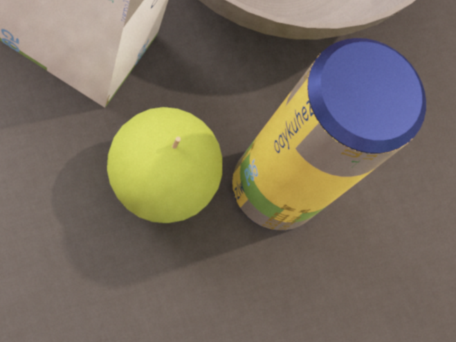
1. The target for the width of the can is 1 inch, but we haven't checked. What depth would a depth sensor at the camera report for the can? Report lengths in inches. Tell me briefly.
Close to 12.4 inches.
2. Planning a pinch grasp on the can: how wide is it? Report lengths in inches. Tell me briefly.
roughly 2 inches
